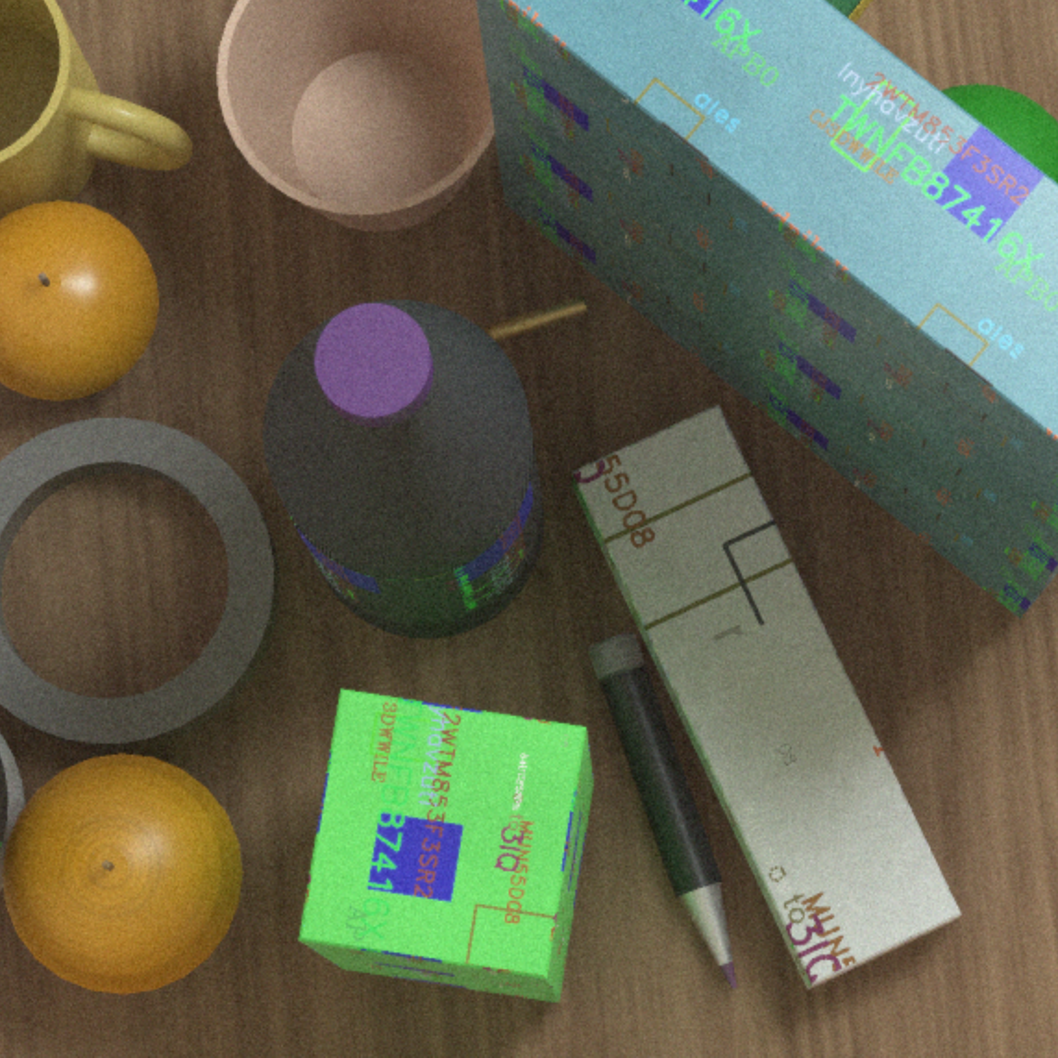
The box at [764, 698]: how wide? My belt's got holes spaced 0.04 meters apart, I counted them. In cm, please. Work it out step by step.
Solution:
Depth ≈ 141.6 cm
Endpoints: (687, 732), (839, 660)
Size in pixels = √((839 − 687)² + (732 − 660)²) = 168 px
Focal length ≈ 4520 px
Actual size = depth × size in pixels ÷ focal length = 141.6 × 168 ÷ 4520 = 5.3 cm
